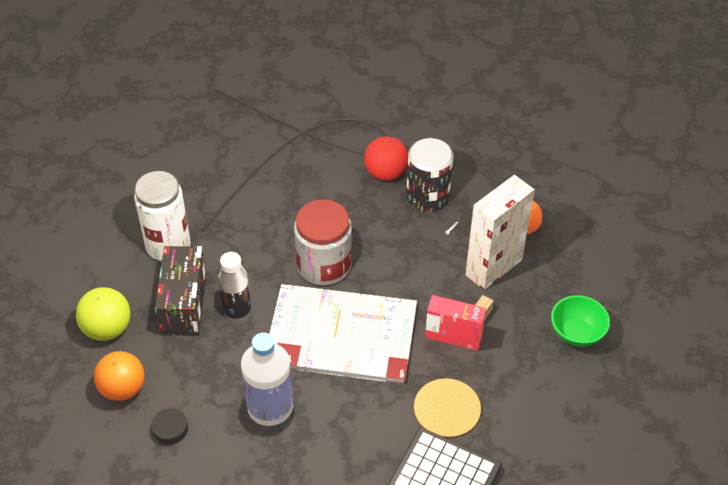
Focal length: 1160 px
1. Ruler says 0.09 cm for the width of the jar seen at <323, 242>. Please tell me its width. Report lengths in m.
0.09 cm can't be right. It looks like about 0.09 m.
